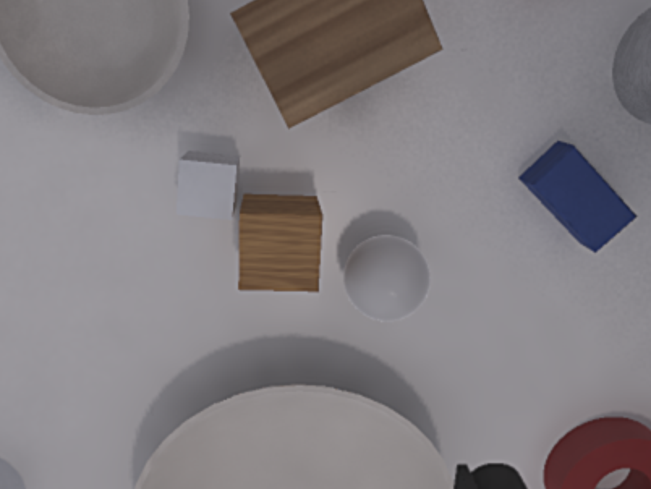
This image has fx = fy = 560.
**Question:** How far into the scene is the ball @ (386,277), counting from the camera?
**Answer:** ~24.4 cm

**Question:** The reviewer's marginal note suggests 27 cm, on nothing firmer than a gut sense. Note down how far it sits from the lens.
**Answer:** ~24.4 cm

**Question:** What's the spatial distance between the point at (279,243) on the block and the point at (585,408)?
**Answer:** ~20.2 cm

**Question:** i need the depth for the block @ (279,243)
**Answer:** ~23.8 cm

